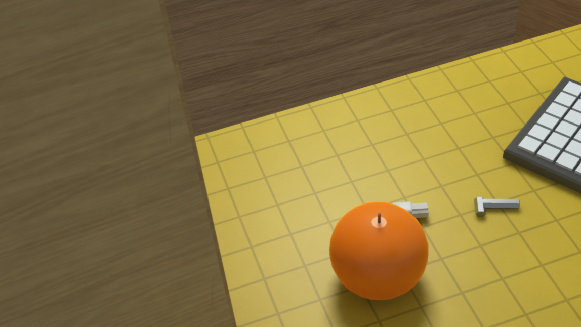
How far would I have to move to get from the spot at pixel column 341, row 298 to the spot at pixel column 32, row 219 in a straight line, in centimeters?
The distance is about 31.9 cm.
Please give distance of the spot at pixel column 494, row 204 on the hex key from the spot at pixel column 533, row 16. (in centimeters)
Close to 125 cm.
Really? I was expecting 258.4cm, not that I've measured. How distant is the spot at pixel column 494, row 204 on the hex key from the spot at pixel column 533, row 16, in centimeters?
Somewhere around 125 cm.
